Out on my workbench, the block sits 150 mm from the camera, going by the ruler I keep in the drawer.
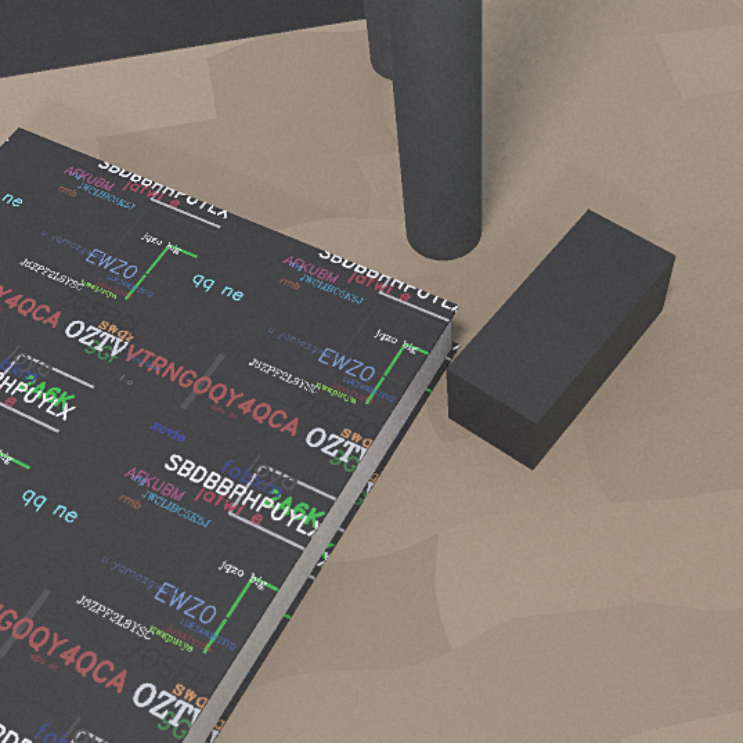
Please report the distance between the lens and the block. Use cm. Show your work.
Depth = 15.0 cm (as stated)
No estimate is needed, so the answer is 15.0 cm.
